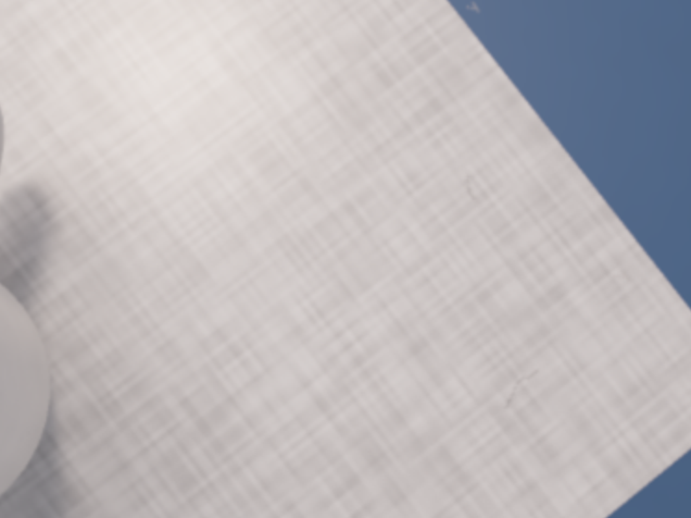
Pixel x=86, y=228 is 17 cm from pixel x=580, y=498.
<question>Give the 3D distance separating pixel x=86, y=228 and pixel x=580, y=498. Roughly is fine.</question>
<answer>17 cm.</answer>
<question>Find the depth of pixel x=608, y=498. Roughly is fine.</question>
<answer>34 cm.</answer>
